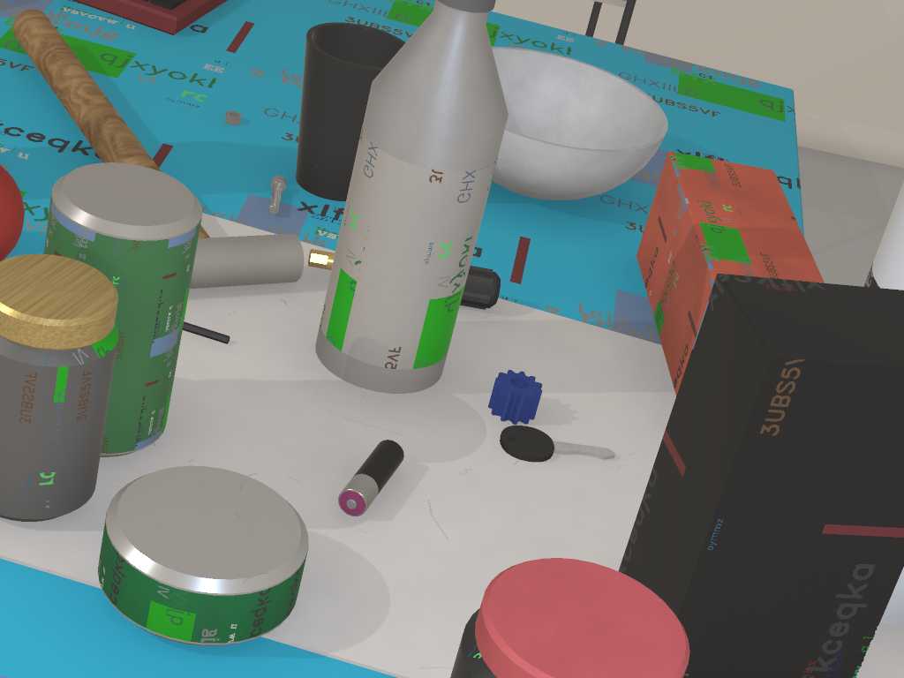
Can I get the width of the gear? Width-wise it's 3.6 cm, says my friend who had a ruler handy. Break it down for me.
True span: about 3.6 cm (as stated)
Answer: 3.6 cm
